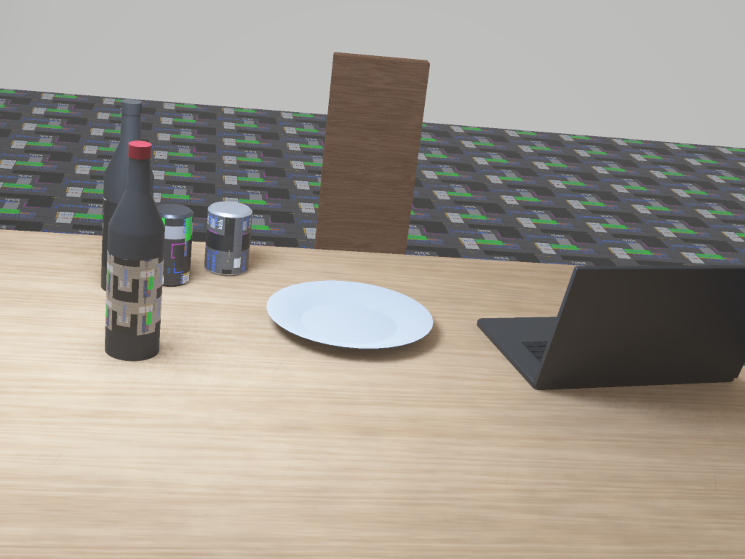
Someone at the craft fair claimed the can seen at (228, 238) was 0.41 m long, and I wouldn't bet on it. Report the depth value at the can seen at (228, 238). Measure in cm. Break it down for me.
True size ≈ 12.3 cm
Edges: (226, 275), (230, 202)
Size in the image = √((230 - 226)² + (275 - 202)²) = 73 px
Focal length ≈ 1160 px
Depth = focal length · true size / size in the image = 1160 · 12.3 / 73 = 195.5 cm
